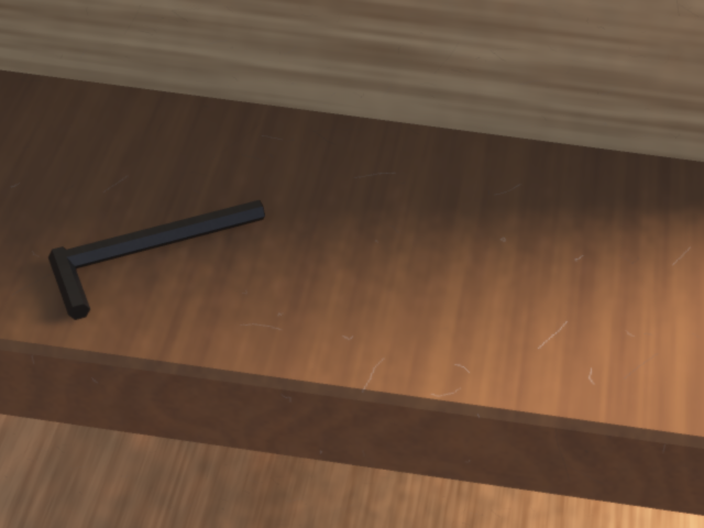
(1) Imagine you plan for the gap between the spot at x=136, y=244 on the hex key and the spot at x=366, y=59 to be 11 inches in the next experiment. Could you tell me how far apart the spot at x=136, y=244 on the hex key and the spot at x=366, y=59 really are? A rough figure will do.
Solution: About 3 inches.
